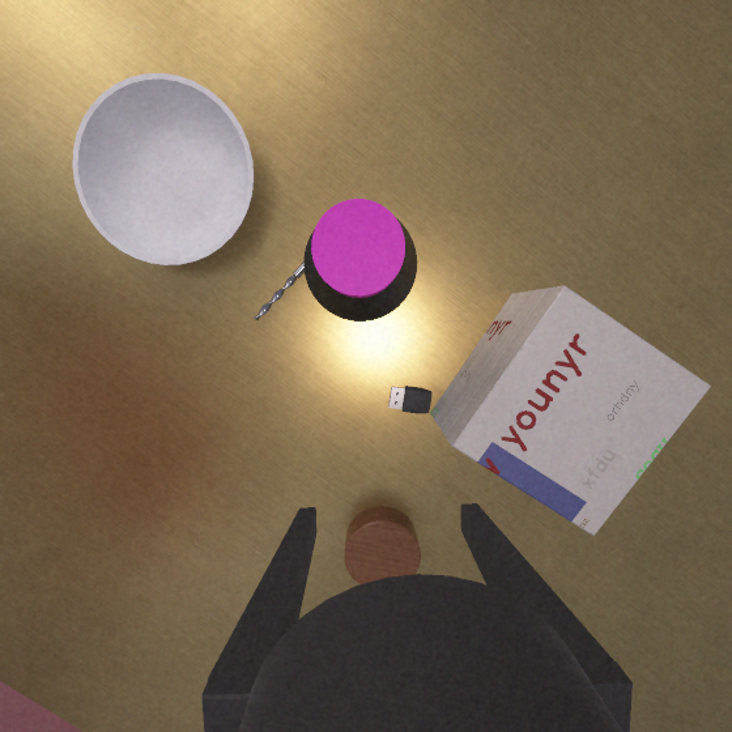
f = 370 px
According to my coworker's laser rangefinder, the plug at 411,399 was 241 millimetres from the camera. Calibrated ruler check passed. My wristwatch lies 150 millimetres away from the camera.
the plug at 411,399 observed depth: 241 millimetres
